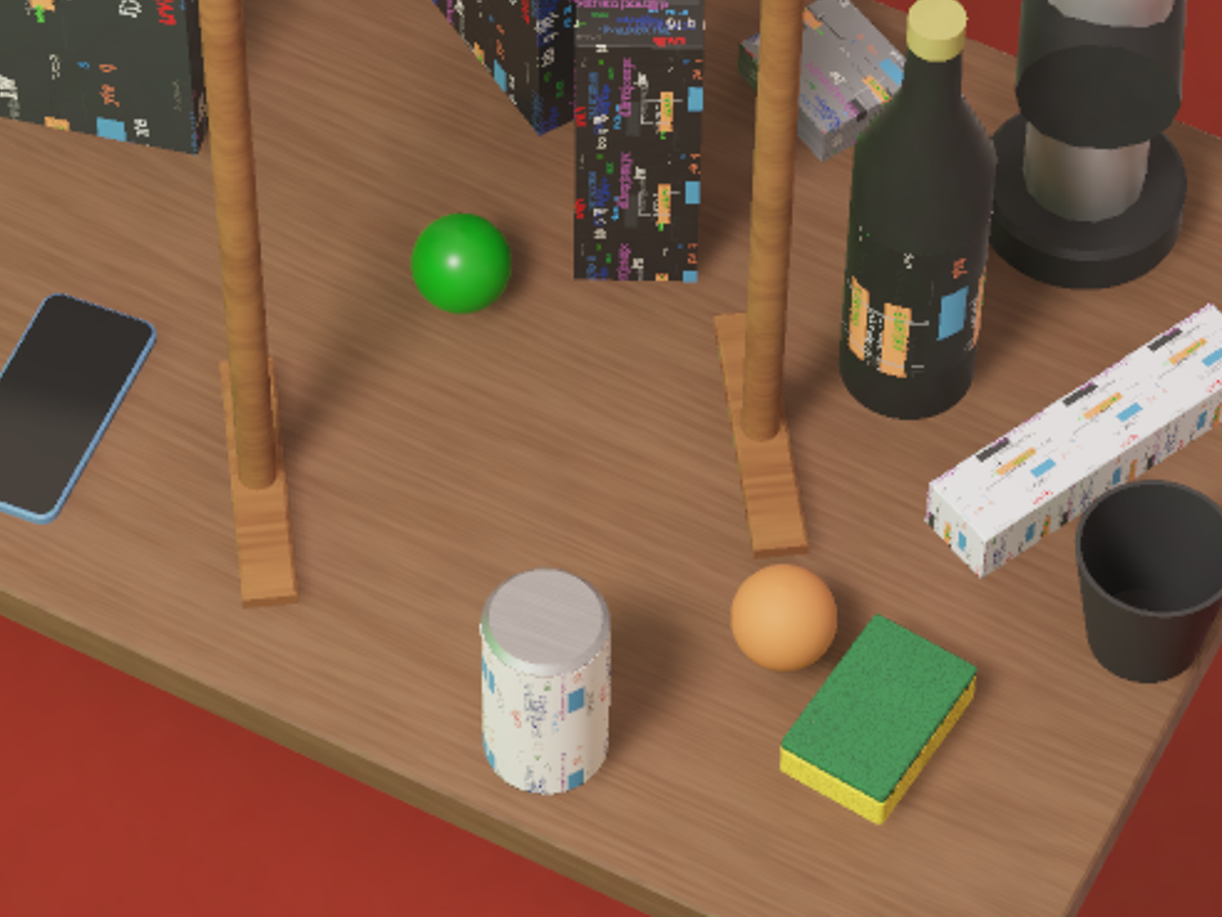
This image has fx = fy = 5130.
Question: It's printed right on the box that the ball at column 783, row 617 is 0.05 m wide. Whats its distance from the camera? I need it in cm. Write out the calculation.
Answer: Actual size = 5.0 cm (as stated)
Opposite edges: (731, 617), (835, 617)
Size in pixels = 835 - 731 = 104 px
Distance = focal length · actual size / size in pixels = 5130 · 5.0 / 104 = 246.6 cm
